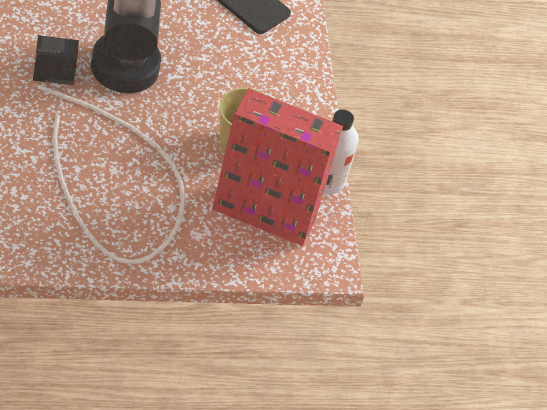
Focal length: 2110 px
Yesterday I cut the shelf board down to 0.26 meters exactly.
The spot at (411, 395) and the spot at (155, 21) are 0.92 meters apart.
